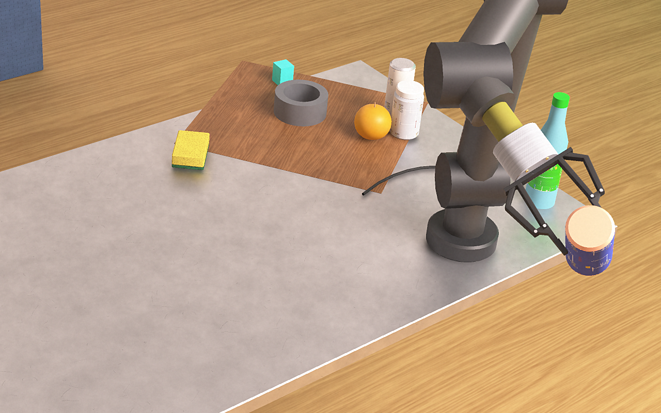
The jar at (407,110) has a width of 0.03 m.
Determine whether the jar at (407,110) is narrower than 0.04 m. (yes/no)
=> Yes.
